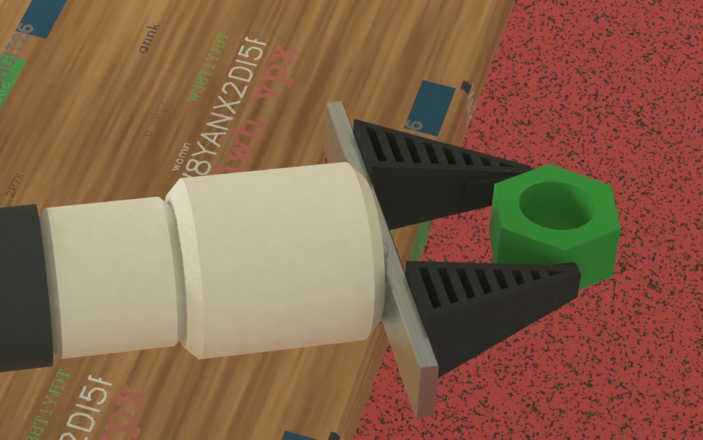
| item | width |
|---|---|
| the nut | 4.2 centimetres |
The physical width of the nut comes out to 4.2 centimetres.
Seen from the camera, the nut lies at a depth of 64.9 centimetres.
